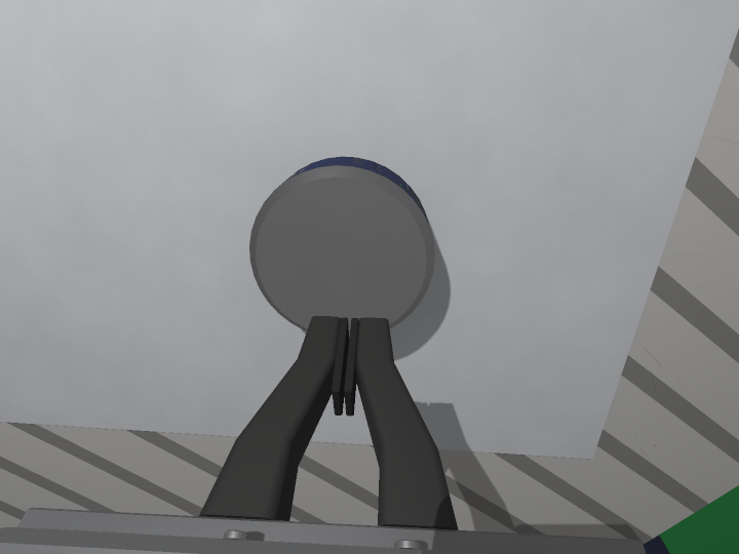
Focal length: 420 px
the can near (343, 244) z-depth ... 18.7 centimeters.
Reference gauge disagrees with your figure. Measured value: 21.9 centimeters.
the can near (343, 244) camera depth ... 21.9 centimeters.
